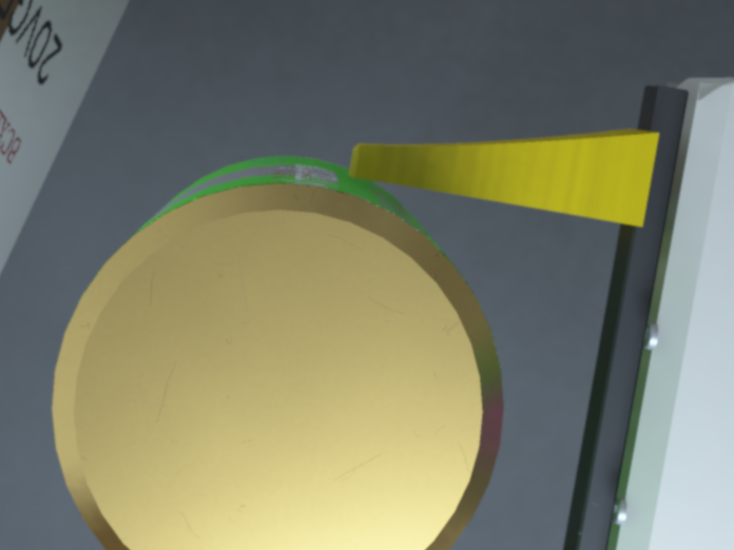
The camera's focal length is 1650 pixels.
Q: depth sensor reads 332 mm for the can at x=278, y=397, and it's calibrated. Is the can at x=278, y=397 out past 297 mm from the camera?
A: yes
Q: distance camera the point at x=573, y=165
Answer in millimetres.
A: approx. 385 mm
